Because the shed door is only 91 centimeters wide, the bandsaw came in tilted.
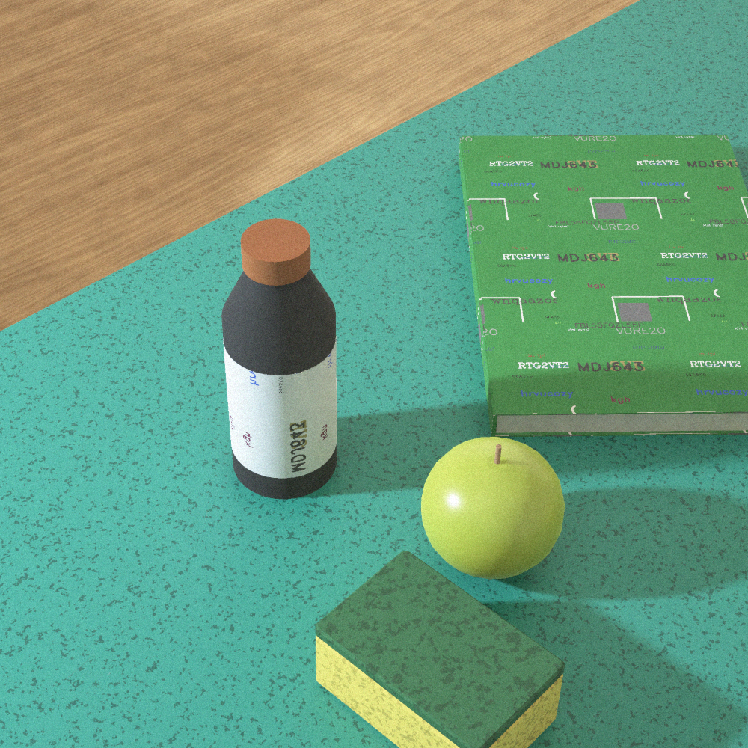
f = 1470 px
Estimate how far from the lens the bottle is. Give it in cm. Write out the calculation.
Actual span ≈ 5.0 cm
Edges: (224, 359), (336, 357)
Span in pixels = √((336 - 224)² + (359 - 357)²) = 112 px
Distance from the camera = focal length · actual span / span in pixels = 1470 · 5.0 / 112 = 65.6 cm
